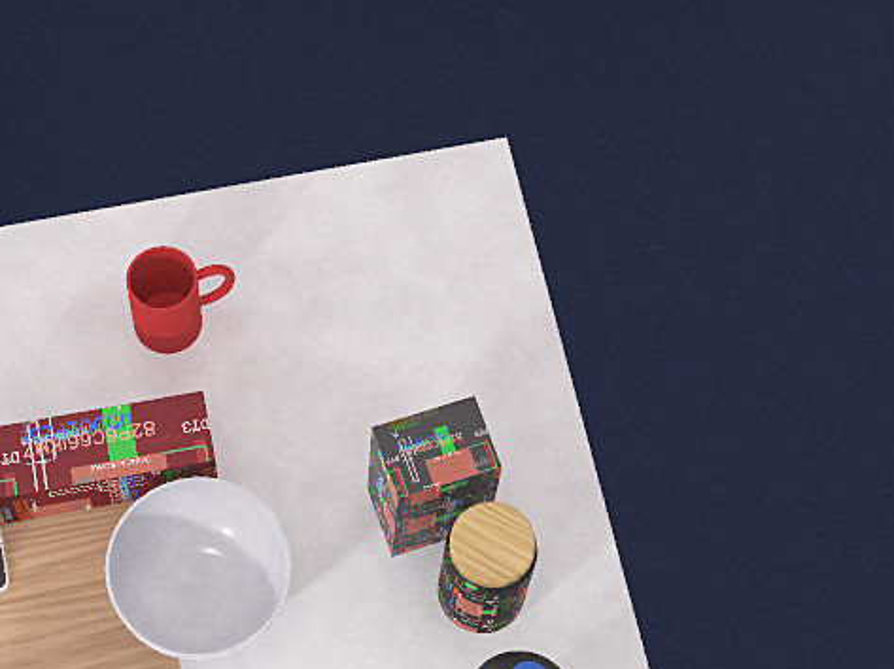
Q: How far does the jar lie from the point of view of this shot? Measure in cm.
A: 189 centimetres
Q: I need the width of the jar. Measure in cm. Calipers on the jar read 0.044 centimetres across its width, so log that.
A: It looks closer to 8 centimetres, so I'd double-check that 0.044 centimetres.
